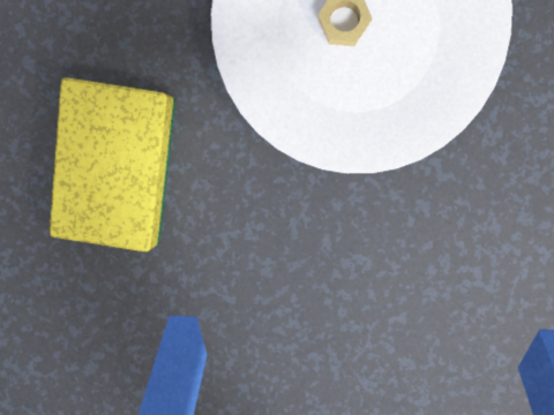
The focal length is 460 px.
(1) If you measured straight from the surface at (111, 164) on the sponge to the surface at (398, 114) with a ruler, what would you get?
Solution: Approximately 20.8 cm
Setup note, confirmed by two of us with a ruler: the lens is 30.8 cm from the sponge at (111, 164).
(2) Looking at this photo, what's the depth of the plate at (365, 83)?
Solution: Approximately 30.6 cm
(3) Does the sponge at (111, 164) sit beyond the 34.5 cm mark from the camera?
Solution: No
